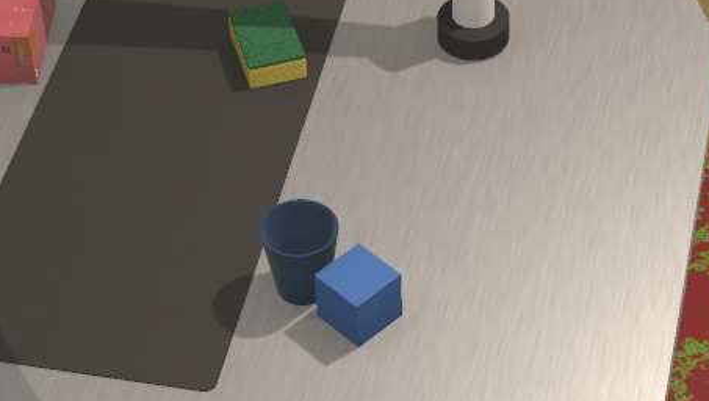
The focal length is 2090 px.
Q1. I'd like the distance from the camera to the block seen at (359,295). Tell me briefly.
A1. 1.94 m from the camera.

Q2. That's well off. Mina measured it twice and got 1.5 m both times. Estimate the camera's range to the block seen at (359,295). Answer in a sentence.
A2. The stated value is 1.5 m.

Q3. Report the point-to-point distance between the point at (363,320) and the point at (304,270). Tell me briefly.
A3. 0.06 m

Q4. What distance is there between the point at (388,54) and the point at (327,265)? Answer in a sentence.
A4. It comes to 0.29 m.

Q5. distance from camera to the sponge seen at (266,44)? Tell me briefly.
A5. 1.72 m from the camera.

